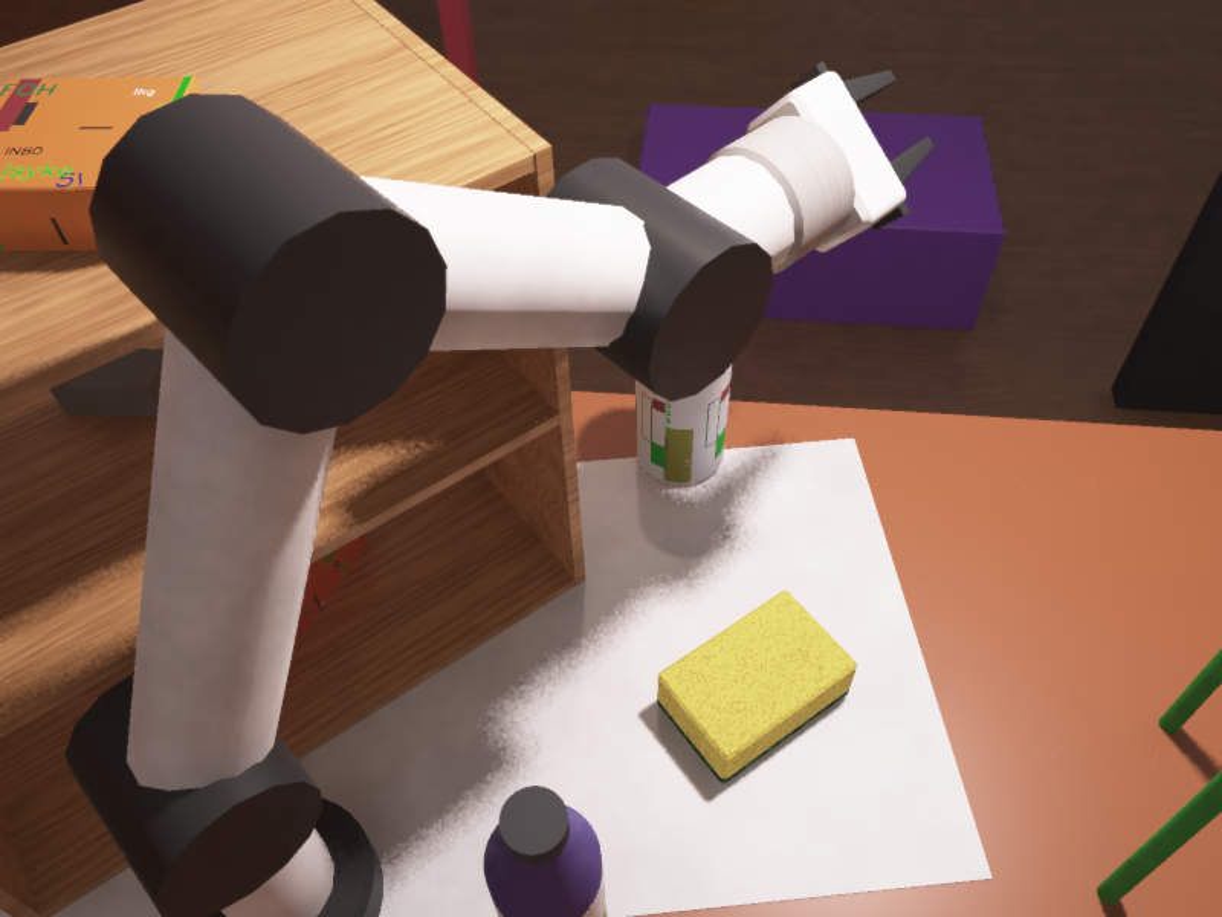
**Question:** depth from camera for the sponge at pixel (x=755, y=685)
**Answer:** 630 mm

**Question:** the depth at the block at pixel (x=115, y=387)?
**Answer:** 575 mm

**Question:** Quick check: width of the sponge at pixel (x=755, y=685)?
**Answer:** 74 mm

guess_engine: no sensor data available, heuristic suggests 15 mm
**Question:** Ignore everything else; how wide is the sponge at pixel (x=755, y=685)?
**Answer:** 74 mm

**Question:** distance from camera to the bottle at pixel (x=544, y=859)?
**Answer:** 448 mm

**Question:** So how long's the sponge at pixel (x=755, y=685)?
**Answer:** 109 mm

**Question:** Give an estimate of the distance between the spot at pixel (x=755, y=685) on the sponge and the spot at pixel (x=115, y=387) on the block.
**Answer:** 403 mm

